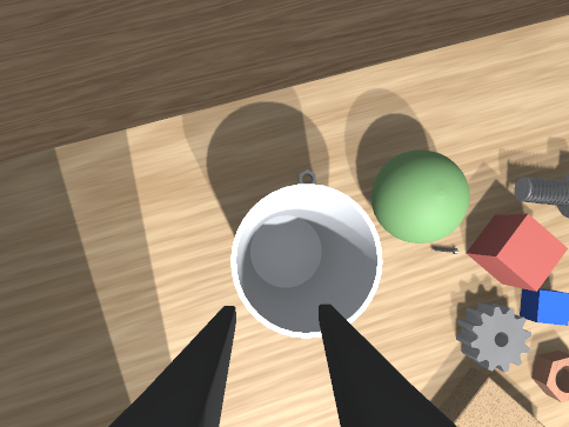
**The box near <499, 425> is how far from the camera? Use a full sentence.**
The depth of the box near <499, 425> is 332 millimetres.

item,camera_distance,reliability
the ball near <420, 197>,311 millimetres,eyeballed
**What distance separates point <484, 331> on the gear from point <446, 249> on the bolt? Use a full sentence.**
The distance from point <484, 331> on the gear to point <446, 249> on the bolt is 66 millimetres.

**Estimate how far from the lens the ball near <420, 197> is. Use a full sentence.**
The ball near <420, 197> sits 287 millimetres from the camera.

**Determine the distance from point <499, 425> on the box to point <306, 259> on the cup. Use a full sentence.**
Point <499, 425> on the box and point <306, 259> on the cup are 187 millimetres apart.

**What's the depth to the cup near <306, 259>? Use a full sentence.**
Along the camera's viewing axis, the cup near <306, 259> is 336 millimetres out.

